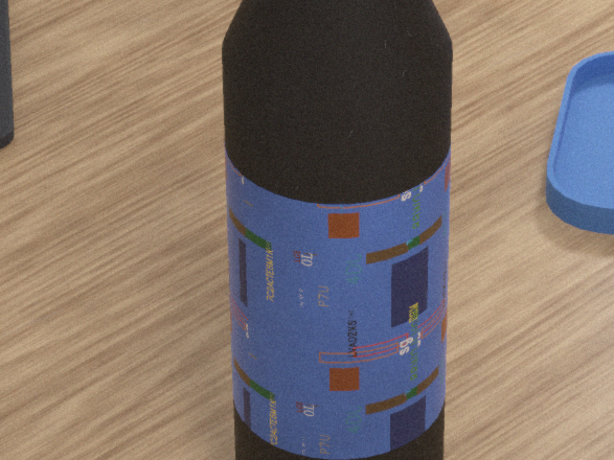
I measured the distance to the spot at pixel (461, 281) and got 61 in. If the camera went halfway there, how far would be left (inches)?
30.5 in.
